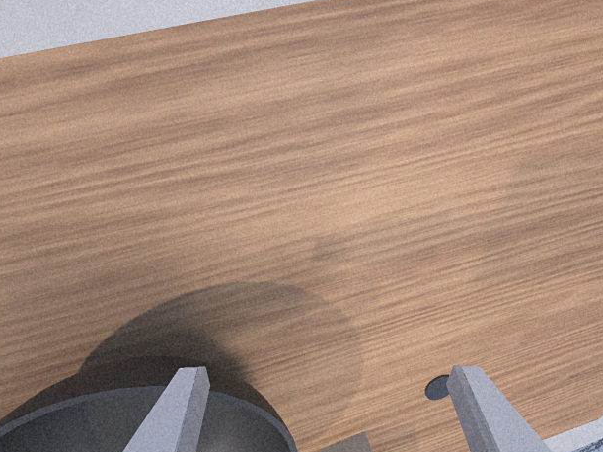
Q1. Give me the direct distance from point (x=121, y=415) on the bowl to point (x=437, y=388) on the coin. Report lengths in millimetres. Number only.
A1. 193

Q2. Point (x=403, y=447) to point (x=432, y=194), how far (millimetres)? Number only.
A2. 205

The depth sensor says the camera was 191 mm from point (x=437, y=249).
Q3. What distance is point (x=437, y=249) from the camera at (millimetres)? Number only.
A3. 191

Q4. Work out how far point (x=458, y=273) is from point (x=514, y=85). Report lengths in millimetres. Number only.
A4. 99

